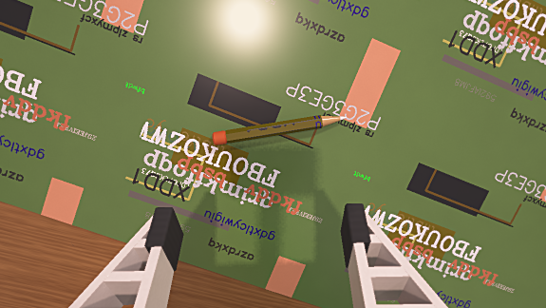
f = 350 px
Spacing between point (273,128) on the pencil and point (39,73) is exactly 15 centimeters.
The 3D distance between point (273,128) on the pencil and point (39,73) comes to 15 centimeters.
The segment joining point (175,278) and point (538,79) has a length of 29 centimeters.
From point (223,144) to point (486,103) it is 18 centimeters.
